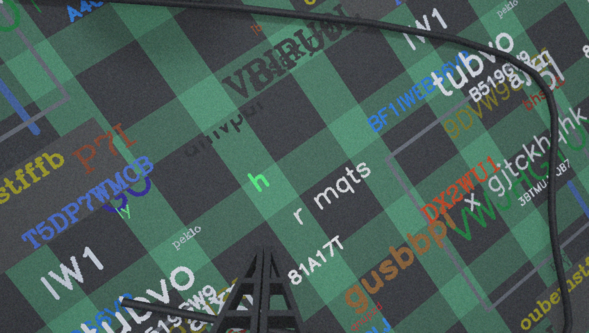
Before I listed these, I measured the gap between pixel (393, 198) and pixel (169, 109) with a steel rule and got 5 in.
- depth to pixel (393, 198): 8 in
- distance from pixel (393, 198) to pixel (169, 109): 5 in
